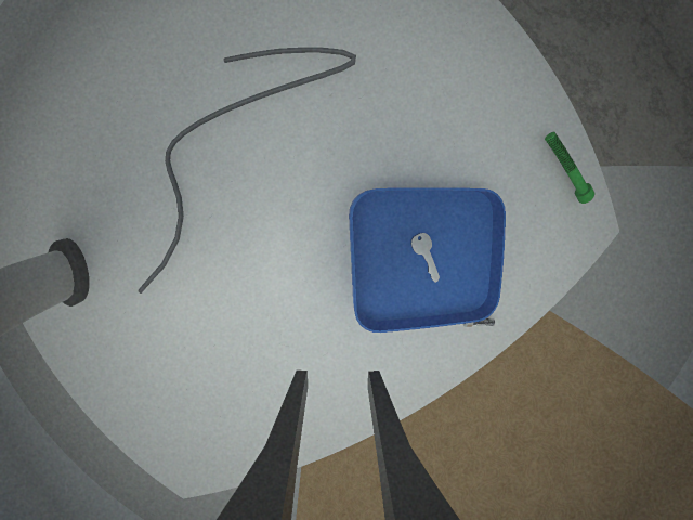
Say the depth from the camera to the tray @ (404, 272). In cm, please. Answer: 25.4 cm
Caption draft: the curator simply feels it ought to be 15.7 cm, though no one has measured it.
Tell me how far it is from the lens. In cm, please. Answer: 25.4 cm
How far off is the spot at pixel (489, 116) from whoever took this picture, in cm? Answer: 22.5 cm
